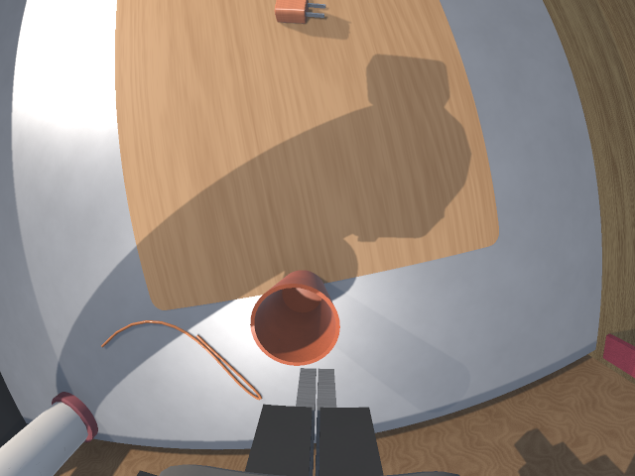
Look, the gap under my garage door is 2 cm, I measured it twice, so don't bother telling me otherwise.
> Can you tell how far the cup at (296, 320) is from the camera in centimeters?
Approximately 28.5 cm
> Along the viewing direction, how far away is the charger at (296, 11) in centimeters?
Approximately 24.8 cm
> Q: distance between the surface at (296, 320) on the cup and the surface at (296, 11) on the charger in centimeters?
Approximately 30.1 cm
